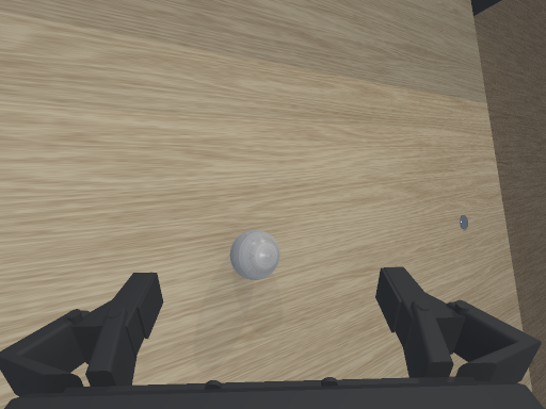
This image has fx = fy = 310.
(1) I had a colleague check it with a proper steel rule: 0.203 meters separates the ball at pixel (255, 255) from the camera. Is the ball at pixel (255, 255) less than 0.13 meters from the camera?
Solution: No.
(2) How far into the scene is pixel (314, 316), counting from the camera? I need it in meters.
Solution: The depth is 0.266 meters.
